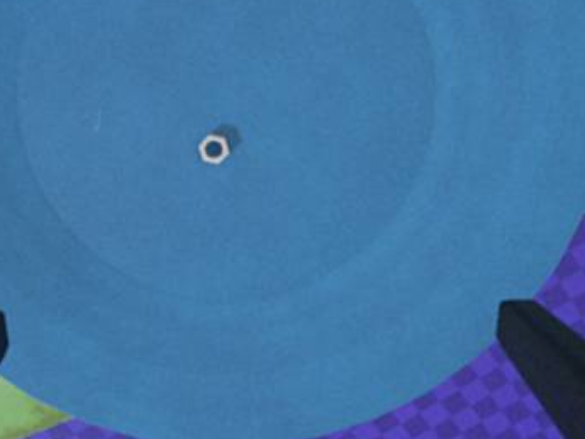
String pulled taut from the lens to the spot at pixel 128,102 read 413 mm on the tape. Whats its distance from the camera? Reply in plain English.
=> Relative to the camera, the spot at pixel 128,102 sits at a depth of 413 mm.
